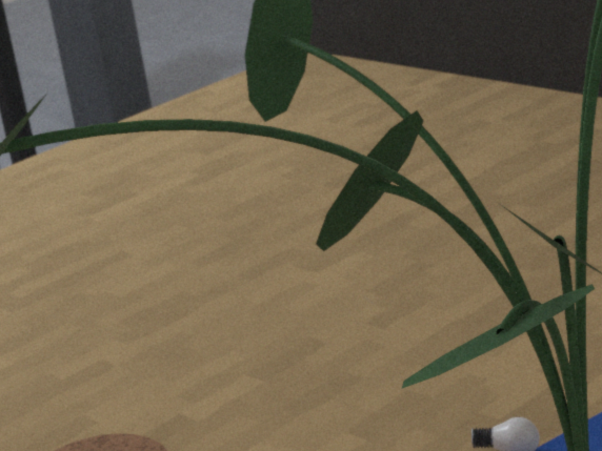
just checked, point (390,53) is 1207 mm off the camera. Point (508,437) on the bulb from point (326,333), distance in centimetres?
16.7 centimeters
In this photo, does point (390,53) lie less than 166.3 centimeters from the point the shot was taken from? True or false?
True
